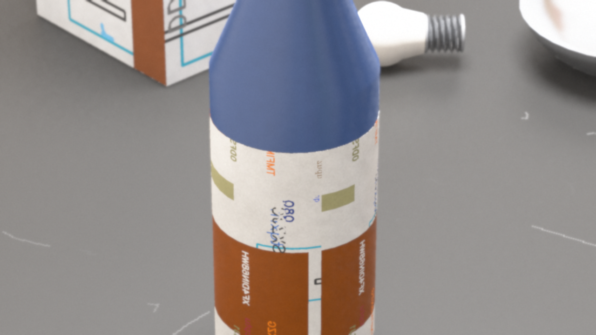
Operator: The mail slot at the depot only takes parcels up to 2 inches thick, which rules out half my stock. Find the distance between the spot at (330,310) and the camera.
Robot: It's roughly 26.4 inches from the lens.
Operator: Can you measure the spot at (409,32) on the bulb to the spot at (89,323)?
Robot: I'd say 8.7 inches.
